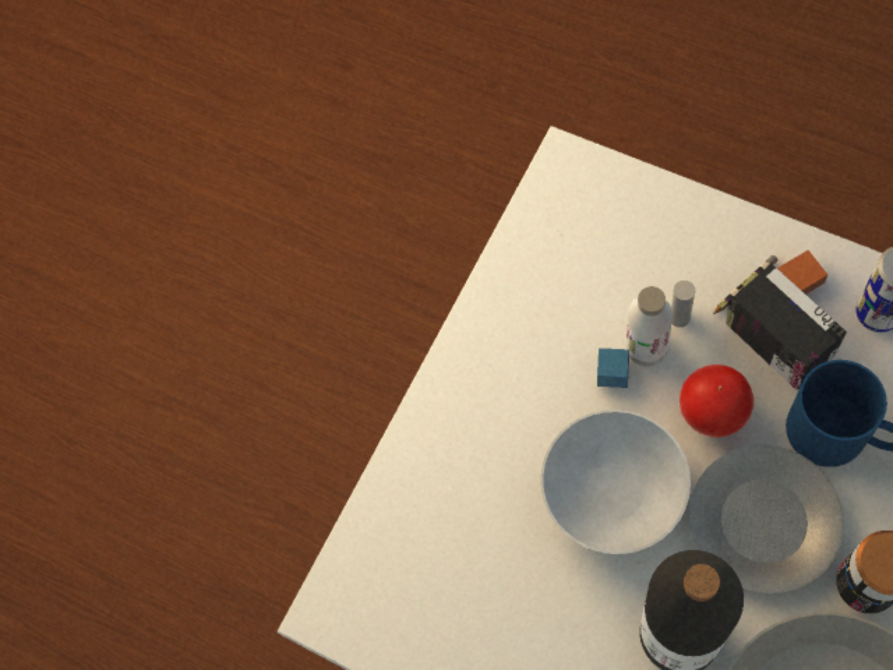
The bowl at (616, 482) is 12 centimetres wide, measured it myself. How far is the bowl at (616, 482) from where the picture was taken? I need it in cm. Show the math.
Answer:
Real span ≈ 12.0 cm (your figure)
Opposite edges: (563, 430), (667, 533)
Apparent span = √((667 - 563)² + (533 - 430)²) = 146 px
Focal length ≈ 1270 px
Distance = focal length · real span / apparent span = 1270 · 12.0 / 146 = 104.4 cm
